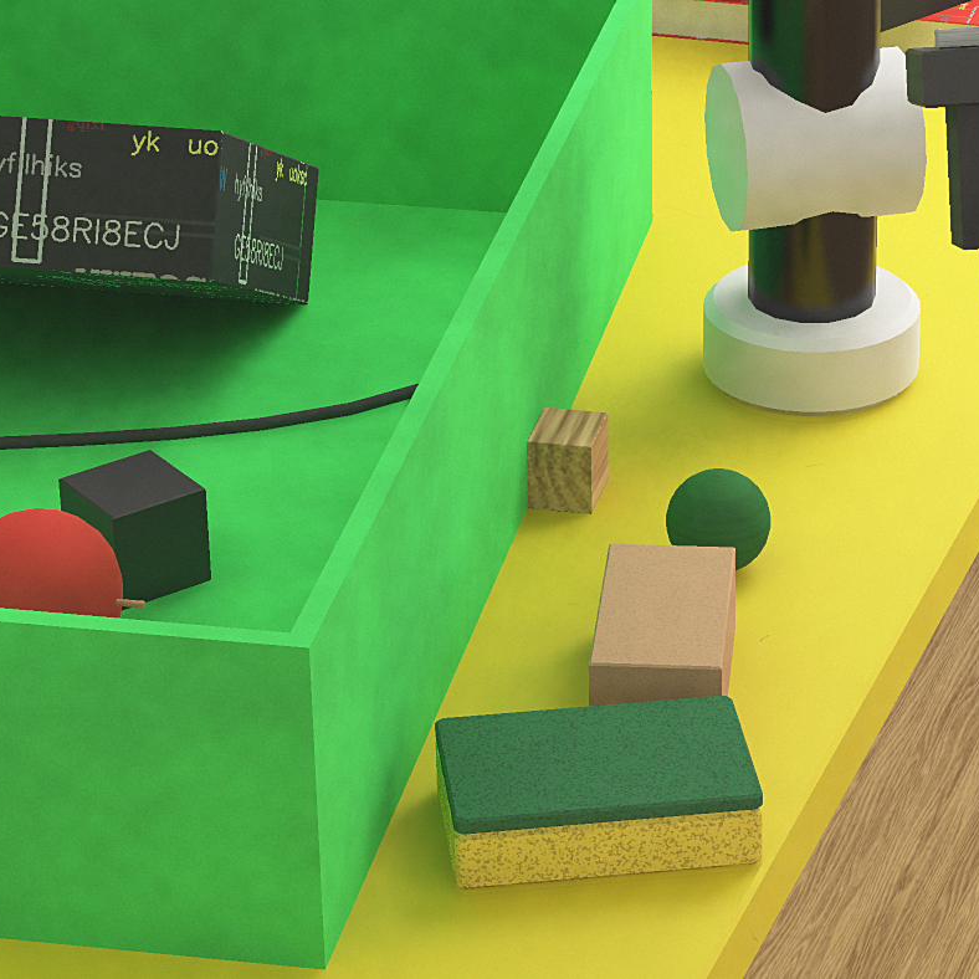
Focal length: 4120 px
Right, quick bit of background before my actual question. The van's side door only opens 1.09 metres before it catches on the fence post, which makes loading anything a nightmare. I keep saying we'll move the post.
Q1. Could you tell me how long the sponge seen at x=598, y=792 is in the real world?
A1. Along its longest axis, the sponge seen at x=598, y=792 measures 0.11 metres.

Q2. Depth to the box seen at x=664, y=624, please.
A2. The box seen at x=664, y=624 has a depth from the camera of 1.46 metres.

